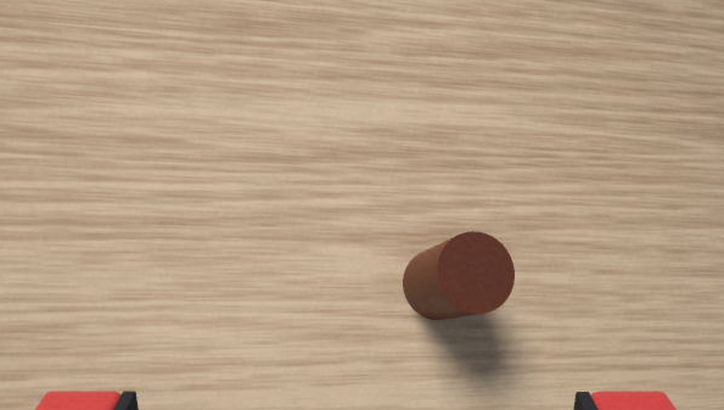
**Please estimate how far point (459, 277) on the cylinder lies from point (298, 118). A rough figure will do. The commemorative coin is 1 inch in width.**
3 inches

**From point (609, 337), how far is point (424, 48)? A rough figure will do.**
4 inches

